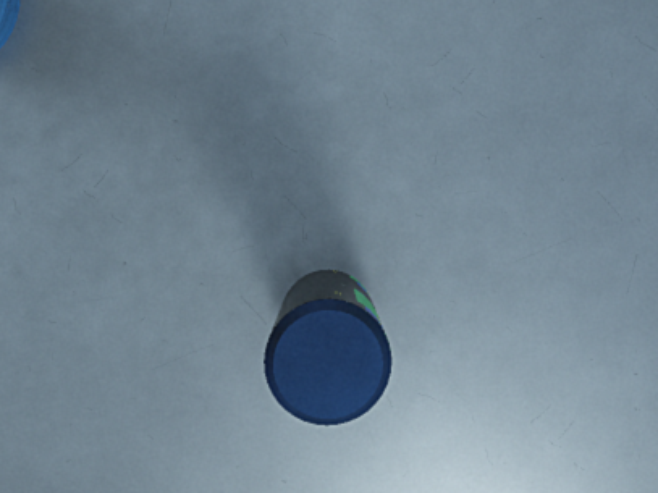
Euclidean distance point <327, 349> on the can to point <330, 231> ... 14 centimetres
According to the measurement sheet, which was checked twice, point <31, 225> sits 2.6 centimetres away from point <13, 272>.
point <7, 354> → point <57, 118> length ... 12.5 centimetres
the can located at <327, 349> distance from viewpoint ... 29.8 centimetres
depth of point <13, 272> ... 41.9 centimetres
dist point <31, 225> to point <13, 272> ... 2.6 centimetres
